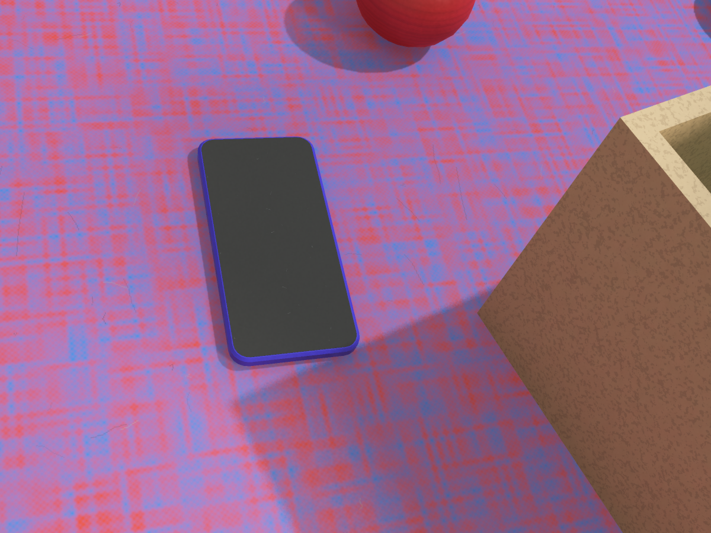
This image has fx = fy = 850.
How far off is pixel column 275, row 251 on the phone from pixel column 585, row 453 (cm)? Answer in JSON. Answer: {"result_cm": 20}
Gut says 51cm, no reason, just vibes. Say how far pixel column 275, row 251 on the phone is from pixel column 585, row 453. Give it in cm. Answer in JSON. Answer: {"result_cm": 20}
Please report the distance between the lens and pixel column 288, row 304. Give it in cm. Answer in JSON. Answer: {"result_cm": 45}
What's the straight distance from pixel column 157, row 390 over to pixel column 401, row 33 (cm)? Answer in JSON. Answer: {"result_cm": 28}
